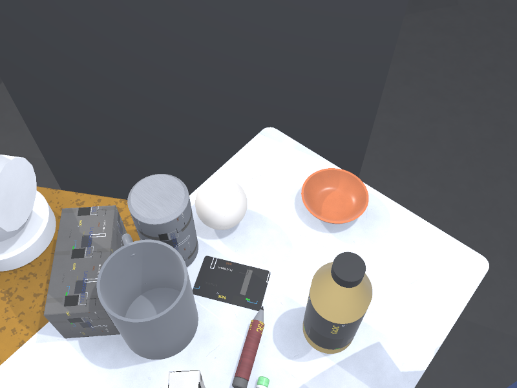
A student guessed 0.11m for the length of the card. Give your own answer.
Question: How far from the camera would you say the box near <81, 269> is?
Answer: 0.545m.

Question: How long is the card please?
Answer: 0.085m.

